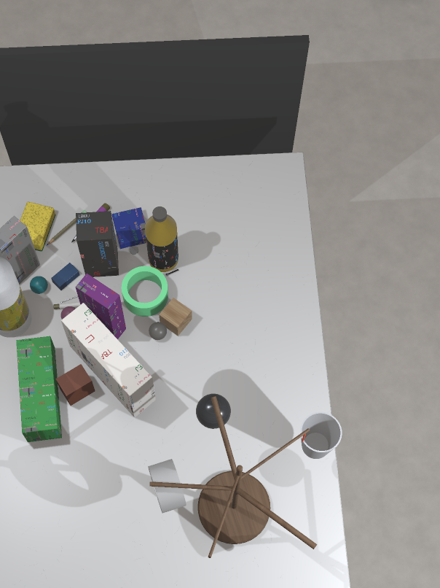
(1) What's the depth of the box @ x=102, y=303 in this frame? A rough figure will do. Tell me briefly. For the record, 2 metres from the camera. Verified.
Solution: From what you told me, 2 metres.
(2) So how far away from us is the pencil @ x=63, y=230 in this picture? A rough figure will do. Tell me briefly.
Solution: Depth: 2.3 metres.
